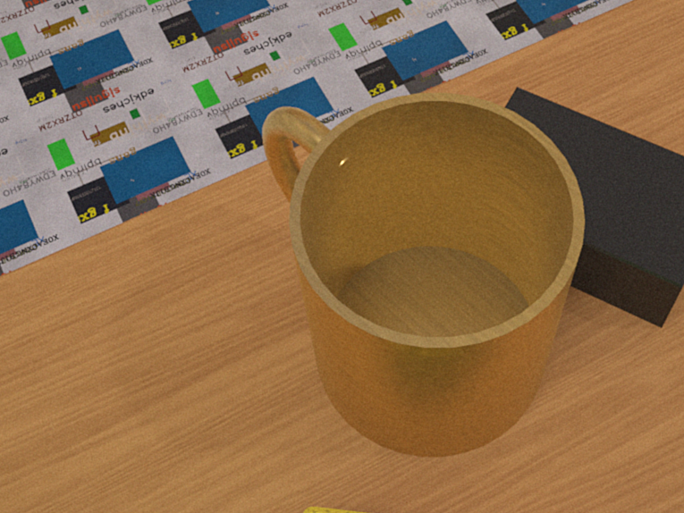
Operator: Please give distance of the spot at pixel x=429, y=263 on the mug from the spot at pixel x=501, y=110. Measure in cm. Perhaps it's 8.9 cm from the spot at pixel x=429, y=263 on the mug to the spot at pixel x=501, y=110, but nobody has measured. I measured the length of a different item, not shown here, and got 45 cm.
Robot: 9.2 cm.
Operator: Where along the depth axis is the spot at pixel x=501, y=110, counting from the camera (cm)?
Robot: 30.4 cm.
